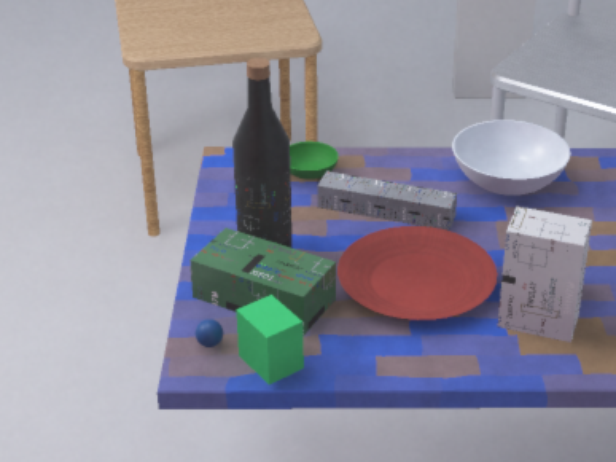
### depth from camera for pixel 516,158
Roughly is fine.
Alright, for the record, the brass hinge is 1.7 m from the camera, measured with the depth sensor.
about 1.9 m

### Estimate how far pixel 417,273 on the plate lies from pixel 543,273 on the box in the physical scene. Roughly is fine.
about 0.2 m

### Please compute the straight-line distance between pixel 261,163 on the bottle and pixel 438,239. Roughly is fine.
about 0.3 m

